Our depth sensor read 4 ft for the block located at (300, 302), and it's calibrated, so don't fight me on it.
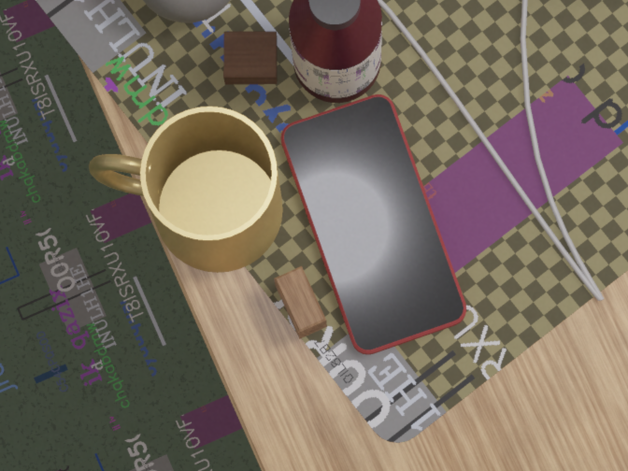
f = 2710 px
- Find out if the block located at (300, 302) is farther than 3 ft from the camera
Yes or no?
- yes
